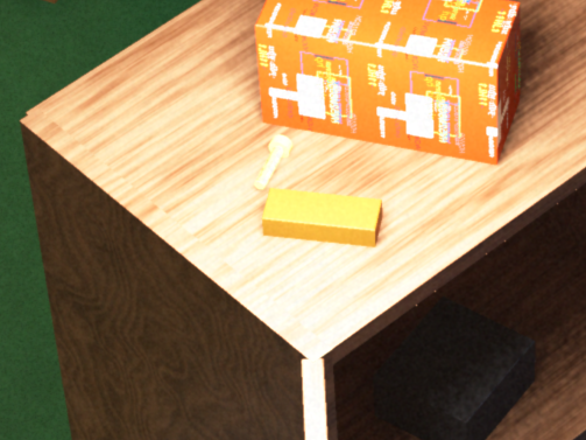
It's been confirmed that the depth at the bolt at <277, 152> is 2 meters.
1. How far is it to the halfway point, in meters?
1 meter
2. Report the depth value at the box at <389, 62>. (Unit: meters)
1.96 meters
